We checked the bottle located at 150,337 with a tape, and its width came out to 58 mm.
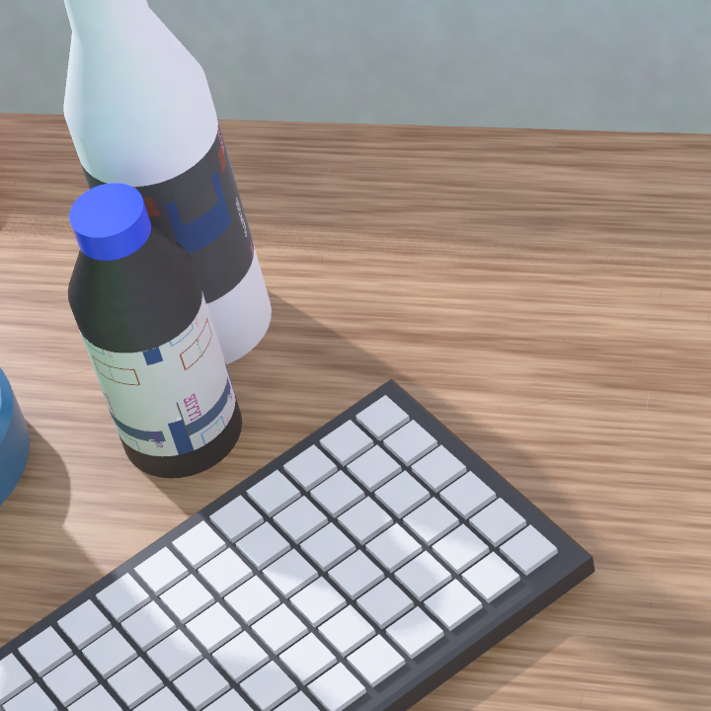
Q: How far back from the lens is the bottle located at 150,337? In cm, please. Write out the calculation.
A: Physical span ≈ 5.8 cm, as given
Edge pixels: (87, 350), (208, 309)
Span in the image = √((208 - 87)² + (350 - 309)²) = 128 px
Focal length ≈ 2380 px
Distance from the camera = focal length × physical span / span in the image = 2380 × 5.8 / 128 = 107.8 cm
